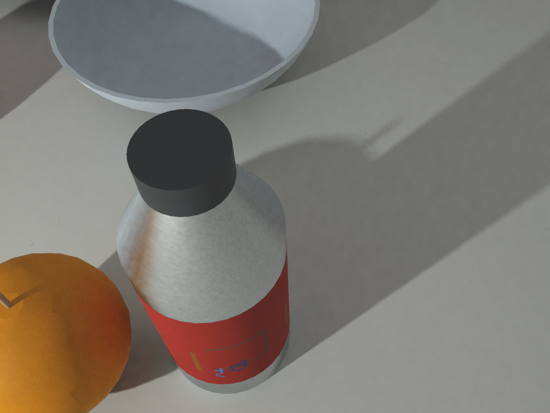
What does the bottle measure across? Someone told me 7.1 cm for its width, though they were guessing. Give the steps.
Distance from the camera: about 18.8 cm
Opposite edges: (135, 290), (283, 208)
Span in the image = sqrt((283 - 135)^2 + (290 - 208)^2) = 169 px
Focal length: about 560 px
Physical span = distance from the camera * span in the image / focal length = 18.8 * 169 / 560 = 5.7 cm
